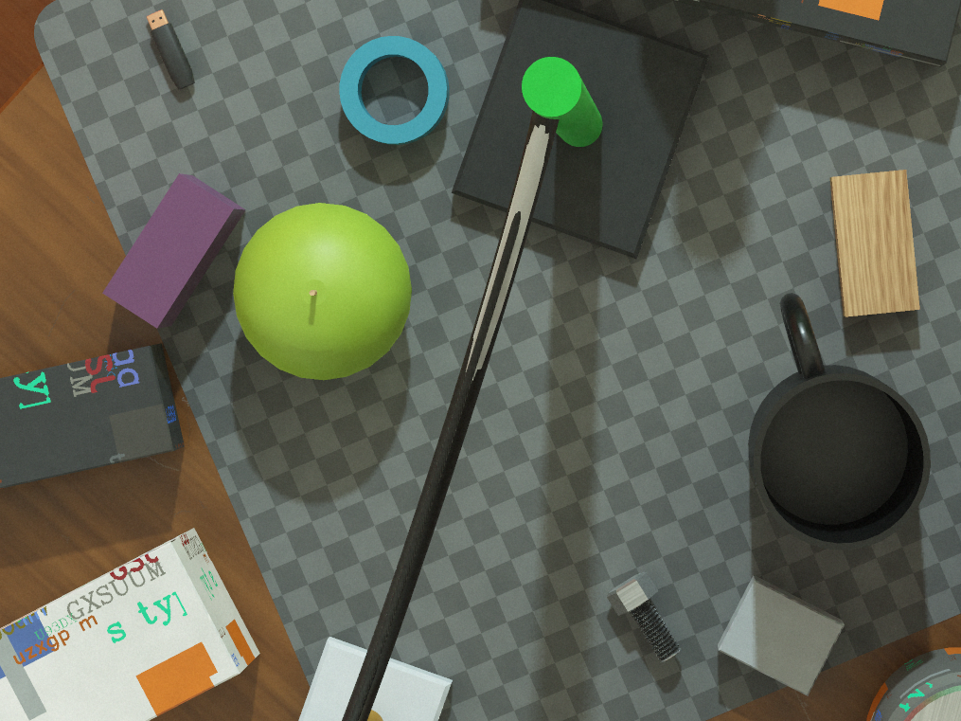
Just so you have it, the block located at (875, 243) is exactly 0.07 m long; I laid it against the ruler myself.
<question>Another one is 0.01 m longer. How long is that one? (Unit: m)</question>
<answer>0.08 m</answer>
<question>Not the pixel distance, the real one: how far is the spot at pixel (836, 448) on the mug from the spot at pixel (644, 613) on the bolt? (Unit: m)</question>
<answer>0.13 m</answer>
